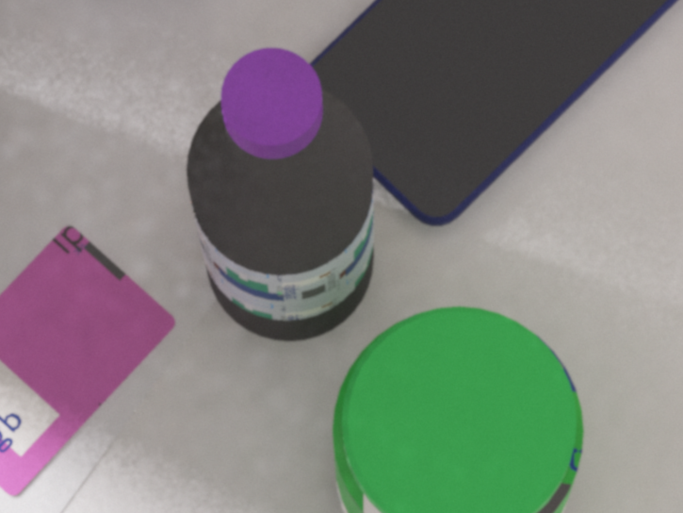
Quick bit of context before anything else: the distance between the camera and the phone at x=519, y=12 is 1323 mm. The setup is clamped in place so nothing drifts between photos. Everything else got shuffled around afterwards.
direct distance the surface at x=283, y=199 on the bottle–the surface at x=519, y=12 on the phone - 211 mm.
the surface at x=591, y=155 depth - 1321 mm.
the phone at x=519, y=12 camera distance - 1323 mm.
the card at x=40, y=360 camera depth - 1306 mm.
